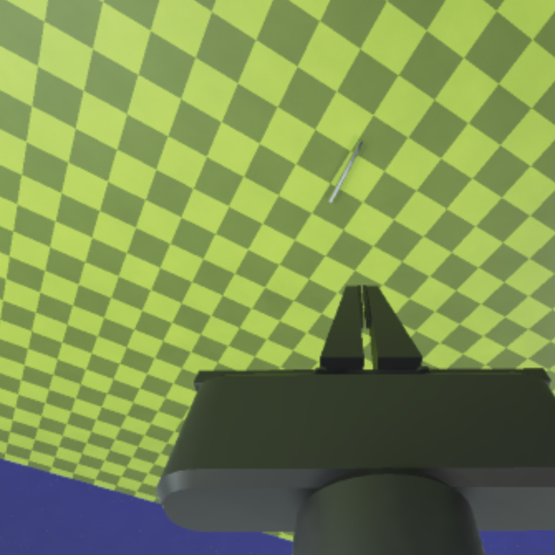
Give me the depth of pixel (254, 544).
2439 mm
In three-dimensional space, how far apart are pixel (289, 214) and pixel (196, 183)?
75 mm
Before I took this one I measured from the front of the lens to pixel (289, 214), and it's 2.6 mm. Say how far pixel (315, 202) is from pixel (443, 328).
178 mm
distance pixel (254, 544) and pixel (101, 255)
2639 mm
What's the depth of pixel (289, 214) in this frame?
2.6 mm can't be right. It looks like about 273 mm.
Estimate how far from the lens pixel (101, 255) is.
334 mm
